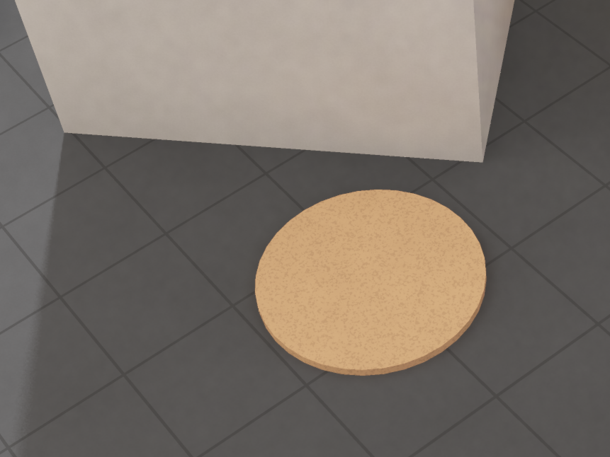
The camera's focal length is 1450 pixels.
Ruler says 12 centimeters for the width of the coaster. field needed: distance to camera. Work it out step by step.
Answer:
True size = 12.0 cm (from the question)
Endpoints: (255, 293), (485, 272)
Apparent size = sqrt((485 - 255)^2 + (293 - 272)^2) = 231 px
Distance = focal length * true size / apparent size = 1450 * 12.0 / 231 = 75.3 cm
